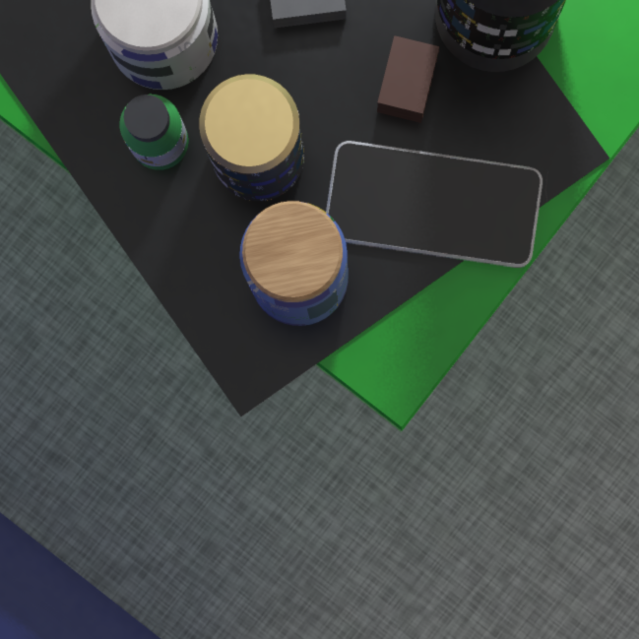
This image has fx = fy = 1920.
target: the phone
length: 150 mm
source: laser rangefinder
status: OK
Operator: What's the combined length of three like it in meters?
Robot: 0.45 meters
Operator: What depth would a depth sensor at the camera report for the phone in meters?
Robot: 1.37 meters
